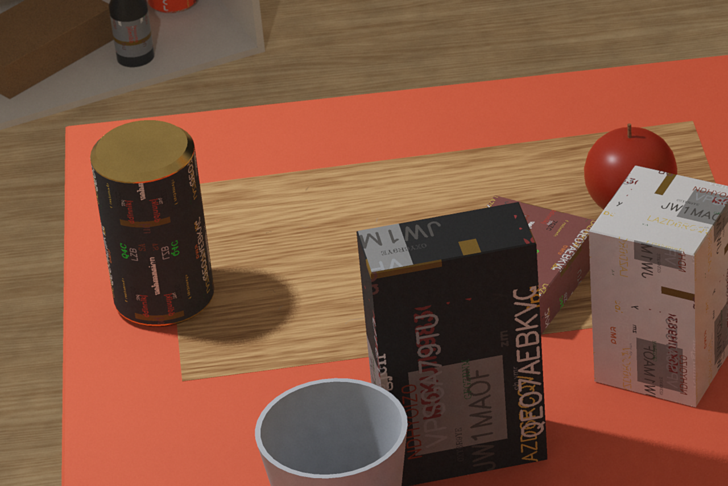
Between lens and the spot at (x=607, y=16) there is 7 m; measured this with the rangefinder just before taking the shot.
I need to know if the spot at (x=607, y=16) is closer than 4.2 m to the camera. No.
